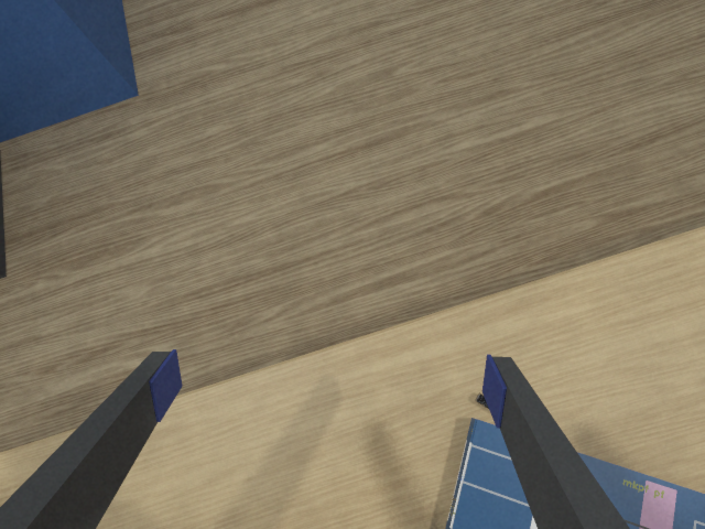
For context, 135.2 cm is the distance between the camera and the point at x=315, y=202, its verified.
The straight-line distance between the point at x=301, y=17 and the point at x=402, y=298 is 107.4 cm.
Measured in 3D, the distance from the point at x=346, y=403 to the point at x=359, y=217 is 104.5 cm.
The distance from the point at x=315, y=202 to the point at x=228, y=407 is 108.1 cm.
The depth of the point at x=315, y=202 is 135.2 cm.
